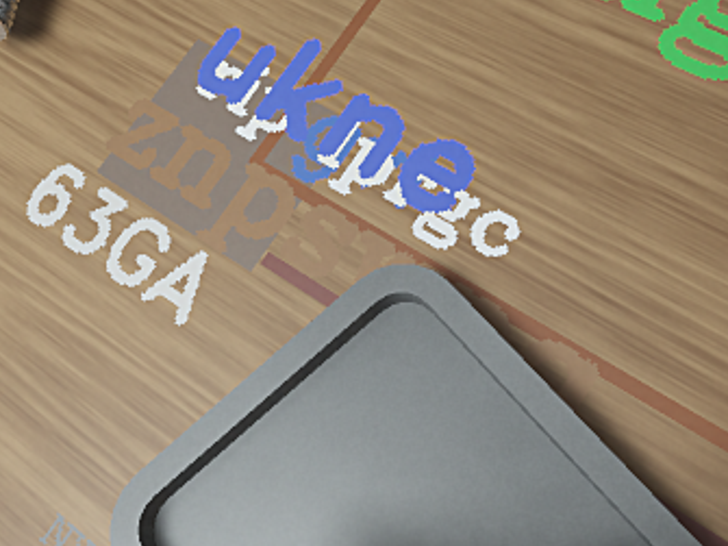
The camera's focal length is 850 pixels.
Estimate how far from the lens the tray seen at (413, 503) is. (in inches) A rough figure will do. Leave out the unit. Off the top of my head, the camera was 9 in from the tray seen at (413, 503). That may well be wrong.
7
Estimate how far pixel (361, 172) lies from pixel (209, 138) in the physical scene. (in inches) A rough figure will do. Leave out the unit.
2
